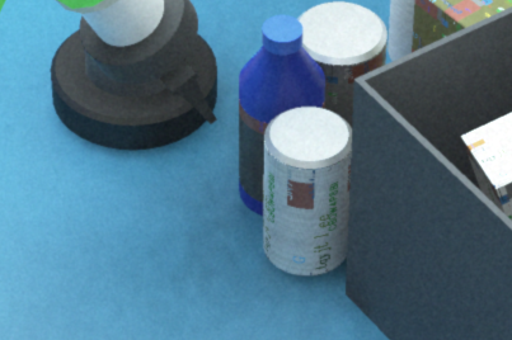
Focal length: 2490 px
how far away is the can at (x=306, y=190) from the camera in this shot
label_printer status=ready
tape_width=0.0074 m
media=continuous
1.83 m
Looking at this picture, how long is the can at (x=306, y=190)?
0.13 m
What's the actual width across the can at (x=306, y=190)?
0.06 m
